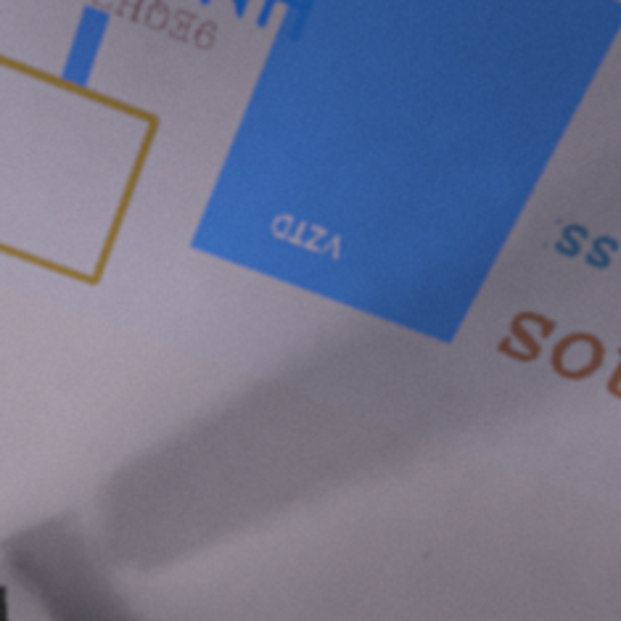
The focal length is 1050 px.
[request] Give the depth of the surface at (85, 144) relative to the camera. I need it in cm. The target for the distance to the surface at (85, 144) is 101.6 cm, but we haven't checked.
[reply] 9 cm
